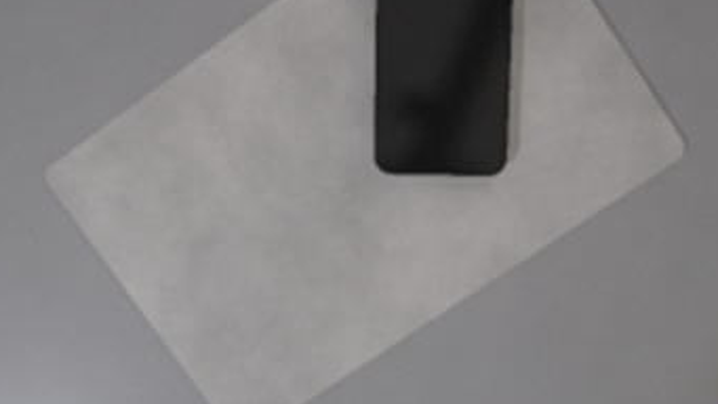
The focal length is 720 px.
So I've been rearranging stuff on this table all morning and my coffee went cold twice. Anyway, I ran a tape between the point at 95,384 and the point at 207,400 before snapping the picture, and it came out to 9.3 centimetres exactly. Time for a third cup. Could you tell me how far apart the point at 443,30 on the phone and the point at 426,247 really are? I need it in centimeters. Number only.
16.4

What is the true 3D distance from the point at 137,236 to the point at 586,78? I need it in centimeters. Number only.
36.6

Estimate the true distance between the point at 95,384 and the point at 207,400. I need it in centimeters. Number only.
9.3

